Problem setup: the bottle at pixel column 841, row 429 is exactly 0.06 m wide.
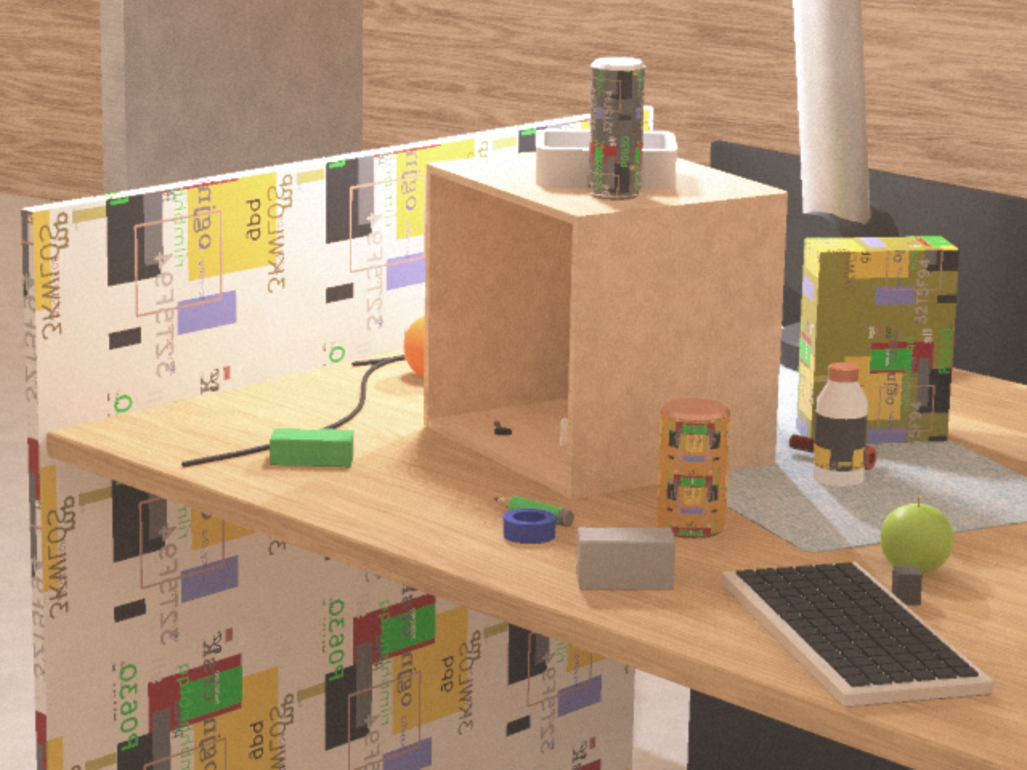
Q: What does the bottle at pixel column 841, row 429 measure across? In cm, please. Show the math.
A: True span ≈ 6.0 cm (as stated)
There's nothing to calculate: the width is 6.0 cm.
